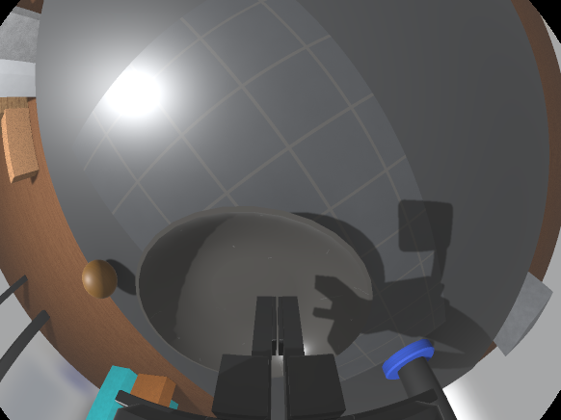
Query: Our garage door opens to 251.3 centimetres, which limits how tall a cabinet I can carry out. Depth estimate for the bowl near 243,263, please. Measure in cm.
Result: 15.6
